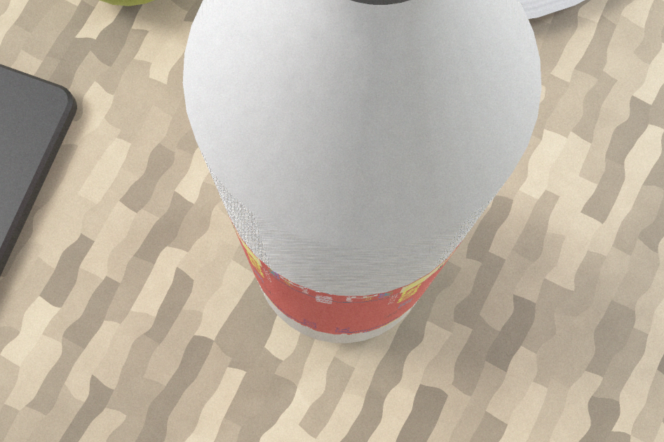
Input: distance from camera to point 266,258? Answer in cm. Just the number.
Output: 26.4
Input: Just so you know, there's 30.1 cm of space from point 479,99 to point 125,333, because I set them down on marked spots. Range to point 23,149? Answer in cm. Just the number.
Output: 45.2
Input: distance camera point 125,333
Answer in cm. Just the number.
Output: 44.2
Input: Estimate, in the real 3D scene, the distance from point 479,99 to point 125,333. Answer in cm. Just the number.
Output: 30.1
